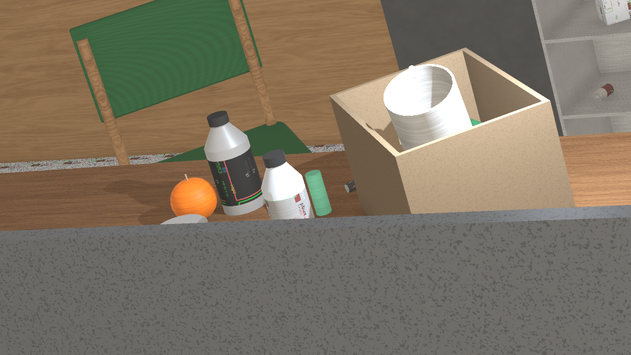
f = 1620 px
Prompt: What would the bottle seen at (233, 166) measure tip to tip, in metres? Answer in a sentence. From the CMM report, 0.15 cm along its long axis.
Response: That 0.15 cm doesn't fit this picture. I'd estimate 0.15 m.

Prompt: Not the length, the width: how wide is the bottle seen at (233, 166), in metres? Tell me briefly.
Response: Looks like 0.06 m.

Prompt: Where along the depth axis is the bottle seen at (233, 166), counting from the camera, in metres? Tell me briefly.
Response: Somewhere near 2.3 m.

